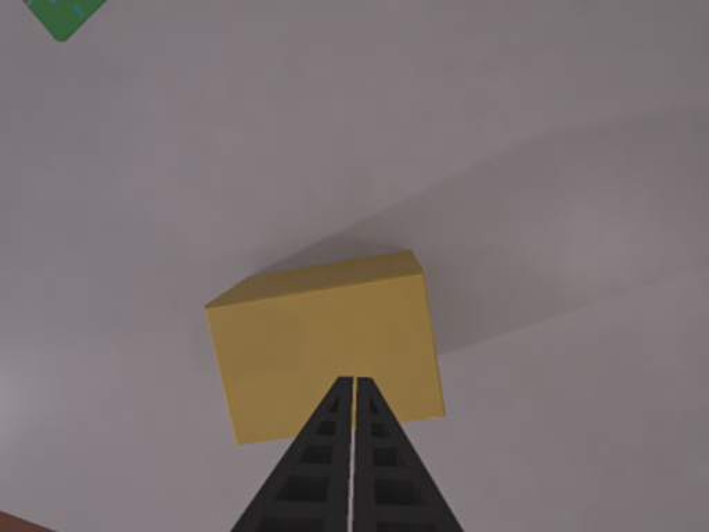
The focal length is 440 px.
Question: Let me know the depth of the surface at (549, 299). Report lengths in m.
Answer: approximately 0.188m

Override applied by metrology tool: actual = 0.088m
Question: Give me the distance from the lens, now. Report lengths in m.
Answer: 0.088m

